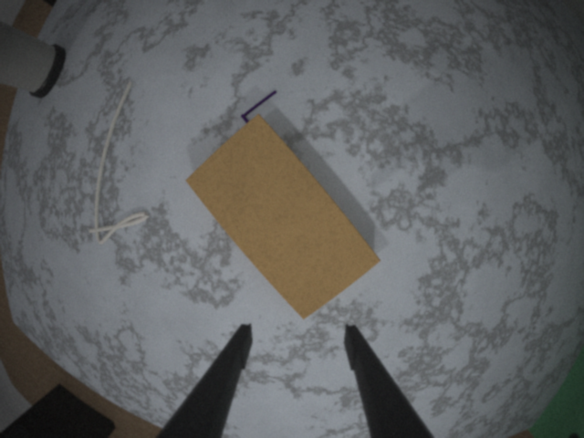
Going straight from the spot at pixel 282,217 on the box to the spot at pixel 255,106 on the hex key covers 4 in.
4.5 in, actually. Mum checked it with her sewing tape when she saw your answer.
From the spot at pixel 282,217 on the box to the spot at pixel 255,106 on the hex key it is 4.5 in.
